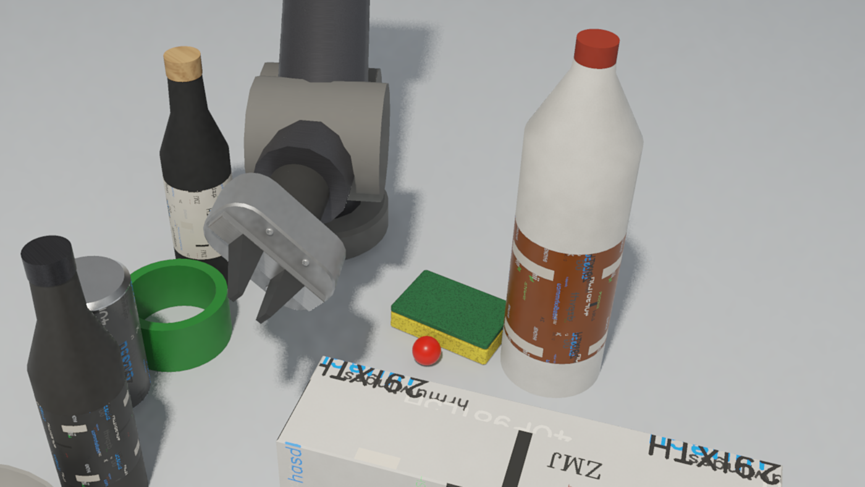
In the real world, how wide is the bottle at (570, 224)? 0.085 m
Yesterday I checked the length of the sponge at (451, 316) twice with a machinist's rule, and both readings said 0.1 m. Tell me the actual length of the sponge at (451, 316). 0.1 m
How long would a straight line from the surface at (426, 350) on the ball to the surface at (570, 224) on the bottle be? 0.192 m
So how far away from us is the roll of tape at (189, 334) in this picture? 0.838 m
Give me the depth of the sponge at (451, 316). 0.889 m
